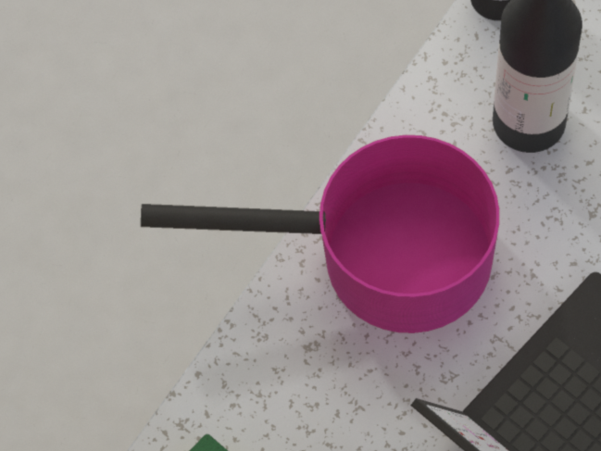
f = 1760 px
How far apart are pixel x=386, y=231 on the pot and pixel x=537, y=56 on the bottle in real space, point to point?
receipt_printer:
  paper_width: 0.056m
~0.25m
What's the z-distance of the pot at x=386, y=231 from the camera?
~1.75m
